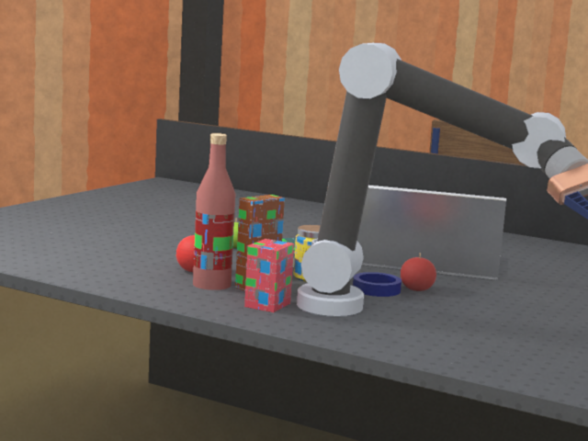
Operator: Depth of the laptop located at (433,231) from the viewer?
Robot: approximately 2.18m
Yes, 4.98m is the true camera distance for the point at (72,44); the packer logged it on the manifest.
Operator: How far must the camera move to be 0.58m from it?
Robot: 4.4m
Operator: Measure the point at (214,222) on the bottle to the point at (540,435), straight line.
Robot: approximately 1.26m
